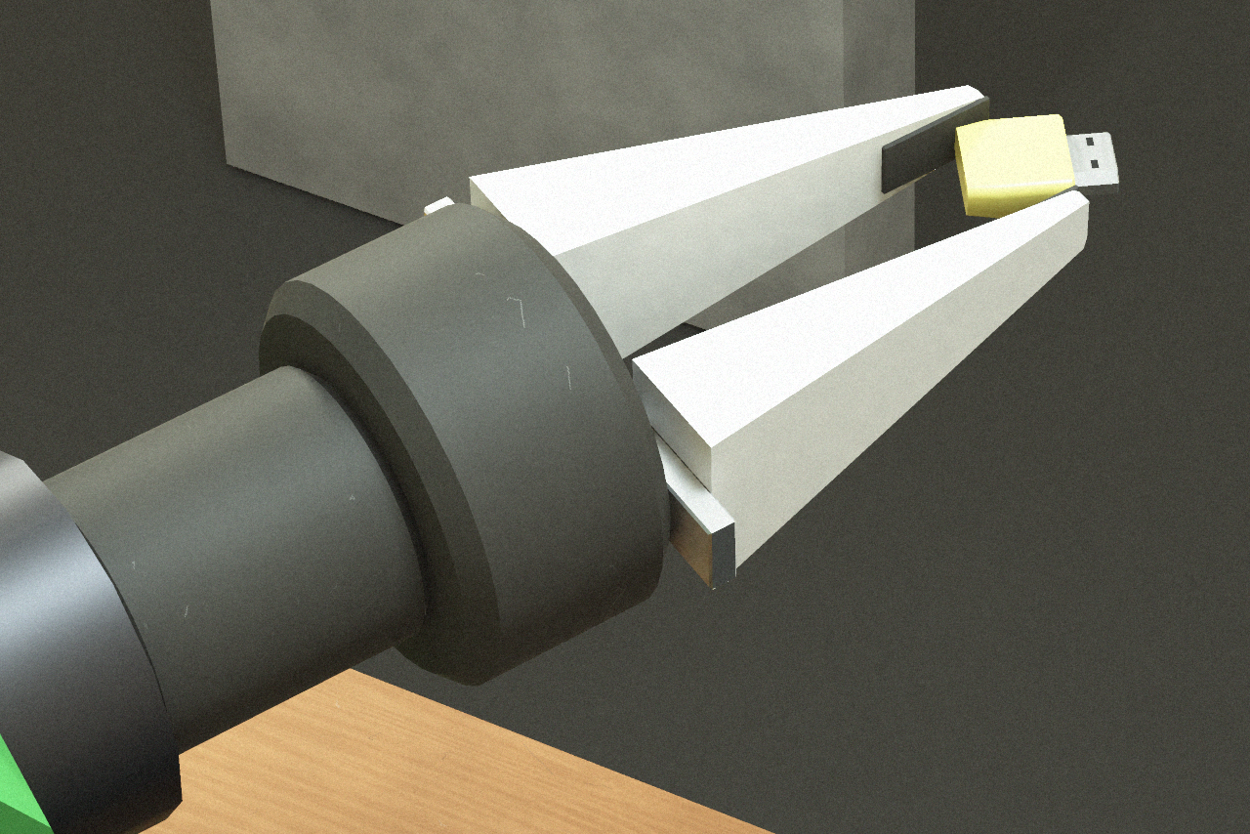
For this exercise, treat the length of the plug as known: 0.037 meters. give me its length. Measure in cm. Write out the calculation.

Actual size ≈ 3.7 cm (from the question)
Answer: 3.7 cm
